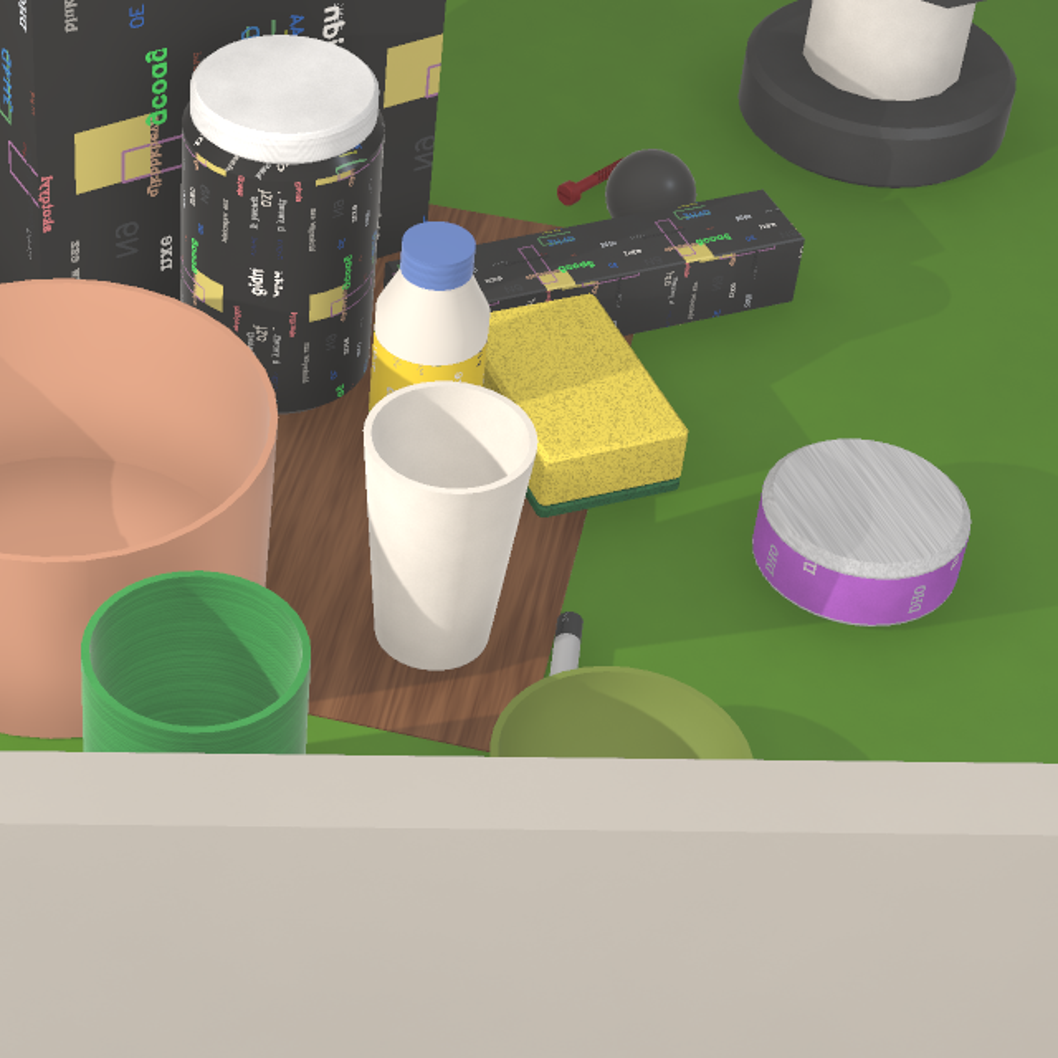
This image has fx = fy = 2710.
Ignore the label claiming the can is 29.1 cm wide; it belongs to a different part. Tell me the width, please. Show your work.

Depth: about 109.9 cm
Endpoints: (759, 507), (963, 558)
Size in pixels = sqrt((963 - 759)^2 + (558 - 507)^2) = 210 px
Actual size = depth * size in pixels / focal length = 109.9 * 210 / 2710 = 8.5 cm
